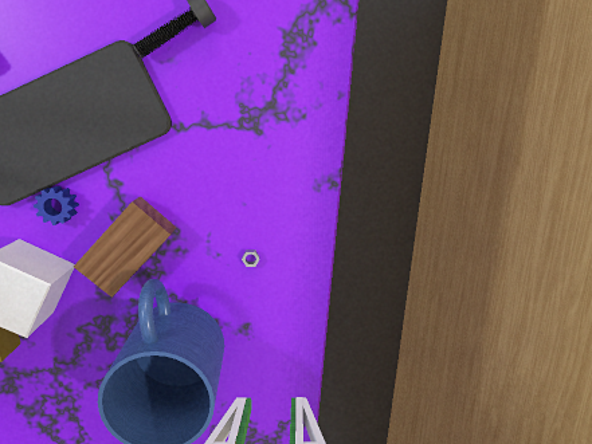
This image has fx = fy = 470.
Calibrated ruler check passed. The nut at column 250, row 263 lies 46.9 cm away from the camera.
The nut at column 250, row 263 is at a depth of 46.9 cm.
